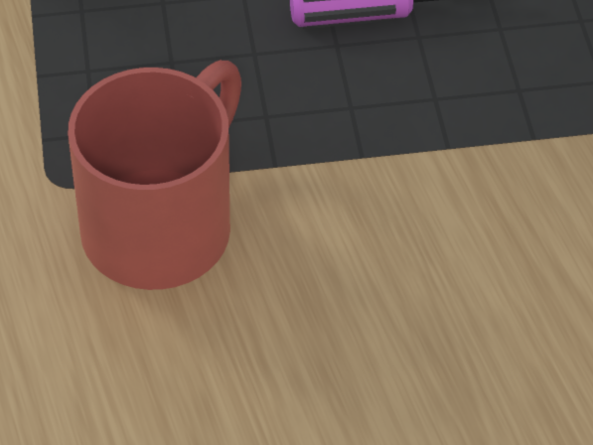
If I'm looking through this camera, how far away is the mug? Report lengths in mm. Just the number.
924
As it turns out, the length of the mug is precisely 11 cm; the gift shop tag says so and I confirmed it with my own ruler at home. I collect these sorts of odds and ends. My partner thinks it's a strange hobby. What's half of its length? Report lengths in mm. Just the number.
55
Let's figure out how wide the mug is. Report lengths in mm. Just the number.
74
